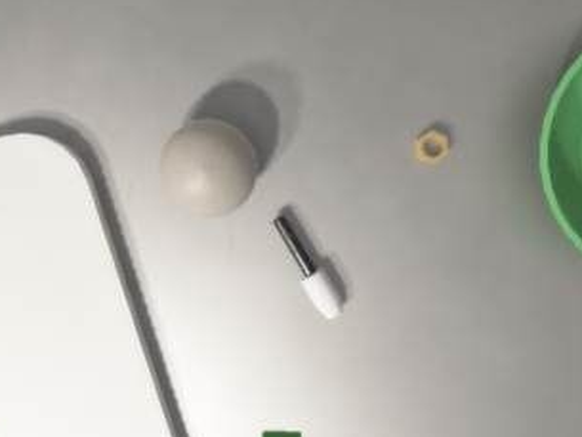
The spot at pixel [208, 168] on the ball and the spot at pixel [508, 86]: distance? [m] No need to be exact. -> 0.14
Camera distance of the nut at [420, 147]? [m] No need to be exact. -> 0.4
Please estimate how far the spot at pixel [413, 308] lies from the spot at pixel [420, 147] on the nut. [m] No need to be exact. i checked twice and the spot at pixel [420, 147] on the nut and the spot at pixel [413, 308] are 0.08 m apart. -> 0.08
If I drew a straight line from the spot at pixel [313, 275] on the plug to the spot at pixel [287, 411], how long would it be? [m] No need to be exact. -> 0.07
